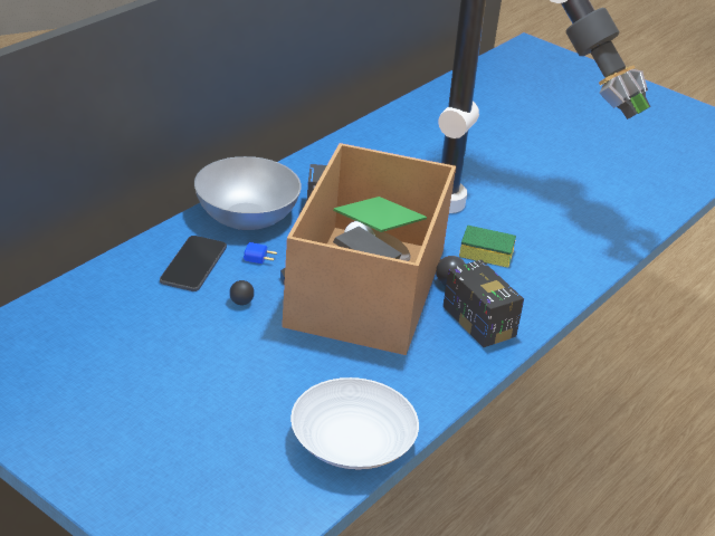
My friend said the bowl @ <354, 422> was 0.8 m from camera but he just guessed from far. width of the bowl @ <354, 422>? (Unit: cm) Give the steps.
Depth ≈ 166.0 cm
Opposite edges: (292, 423), (418, 423)
Size in the image = 418 − 292 = 126 px
Focal length ≈ 1190 px
True size = depth × size in the image ÷ focal length = 166.0 × 126 ÷ 1190 = 17.6 cm
